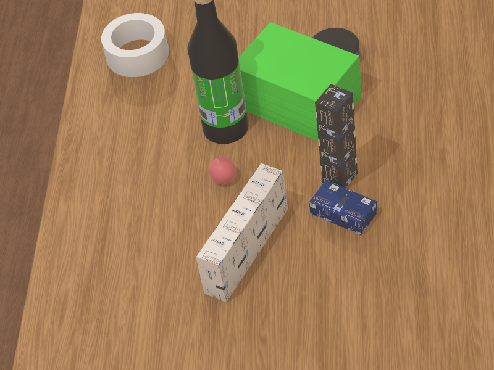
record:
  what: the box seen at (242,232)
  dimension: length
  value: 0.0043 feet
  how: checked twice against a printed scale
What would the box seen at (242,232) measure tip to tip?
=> About 0.7 feet, going by the photo. Is 0.0043 feet a typo?
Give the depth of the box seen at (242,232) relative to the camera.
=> 6.1 feet
